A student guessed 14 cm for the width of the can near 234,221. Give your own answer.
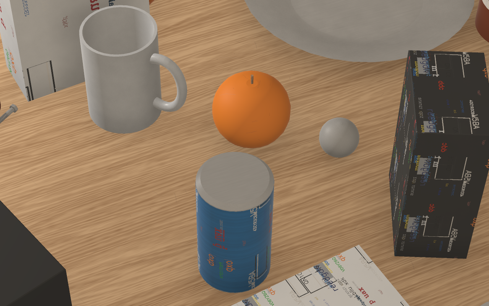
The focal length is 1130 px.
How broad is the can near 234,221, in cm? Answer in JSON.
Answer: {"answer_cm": 6.4}
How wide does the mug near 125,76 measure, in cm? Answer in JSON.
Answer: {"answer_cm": 9.3}
